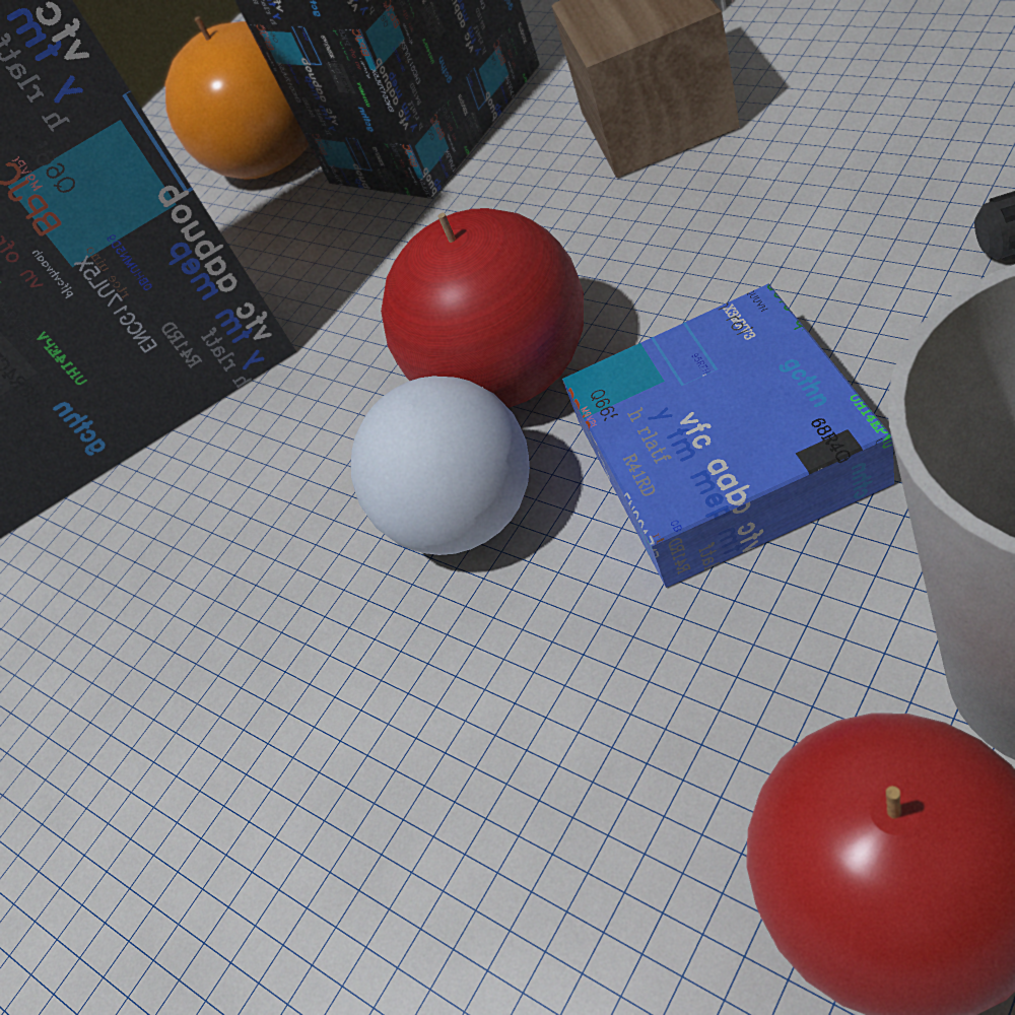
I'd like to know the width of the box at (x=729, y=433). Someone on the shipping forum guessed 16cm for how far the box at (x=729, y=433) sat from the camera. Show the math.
Distance from the camera ≈ 32.6 cm
Endpoints: (612, 485), (844, 377)
Span in the image = √((844 - 612)² + (485 - 377)²) = 256 px
Focal length ≈ 1090 px
Actual span = distance from the camera · span in the image / focal length = 32.6 · 256 / 1090 = 7.7 cm
